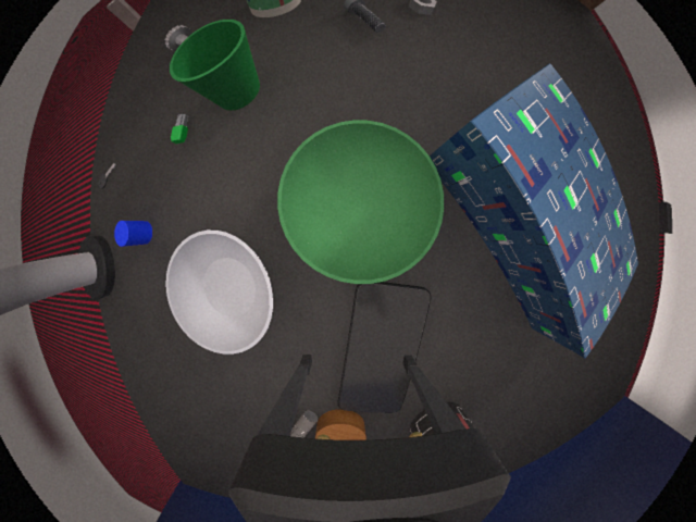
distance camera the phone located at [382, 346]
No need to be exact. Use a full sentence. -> The depth of the phone located at [382, 346] is 23 centimeters.
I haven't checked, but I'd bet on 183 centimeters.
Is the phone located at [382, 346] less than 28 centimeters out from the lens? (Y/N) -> Y
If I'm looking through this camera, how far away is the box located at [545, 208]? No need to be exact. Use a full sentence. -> The box located at [545, 208] sits 12 centimeters from the camera.
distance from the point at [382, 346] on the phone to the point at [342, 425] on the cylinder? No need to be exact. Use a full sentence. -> The 3D distance between the point at [382, 346] on the phone and the point at [342, 425] on the cylinder comes to 10 centimeters.
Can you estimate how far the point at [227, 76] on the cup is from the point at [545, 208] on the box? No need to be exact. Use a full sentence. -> The vector from the point at [545, 208] on the box to the point at [227, 76] on the cup has a length of 26 centimeters.
